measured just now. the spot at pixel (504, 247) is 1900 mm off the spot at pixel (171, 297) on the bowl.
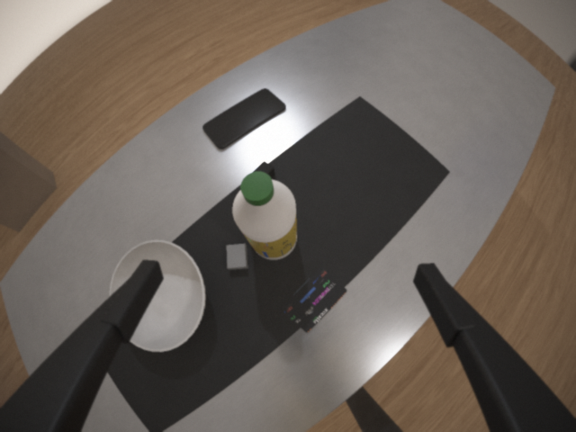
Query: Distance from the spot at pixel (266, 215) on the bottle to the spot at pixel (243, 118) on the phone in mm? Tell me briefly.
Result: I get 359 mm.
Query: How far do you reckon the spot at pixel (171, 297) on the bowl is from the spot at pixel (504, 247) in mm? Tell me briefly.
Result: You said it's 1900 mm.
